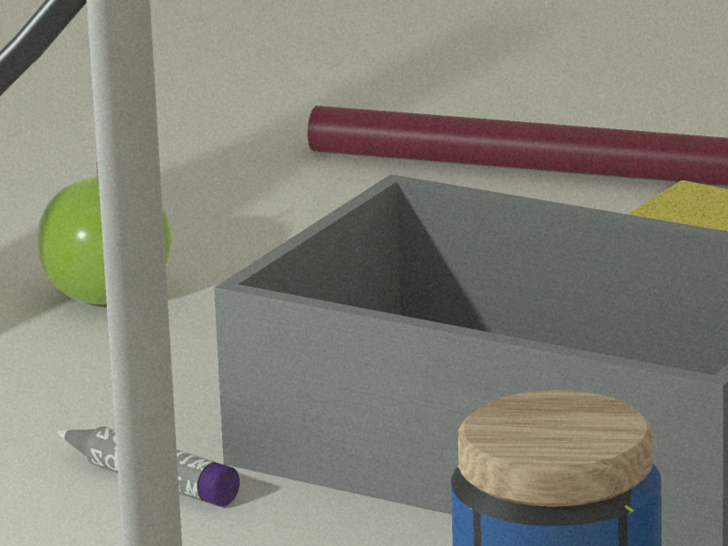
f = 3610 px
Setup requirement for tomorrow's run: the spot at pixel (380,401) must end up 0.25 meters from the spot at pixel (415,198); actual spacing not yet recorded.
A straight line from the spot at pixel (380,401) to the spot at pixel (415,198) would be 0.16 meters long.
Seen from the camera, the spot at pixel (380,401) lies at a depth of 1.53 meters.
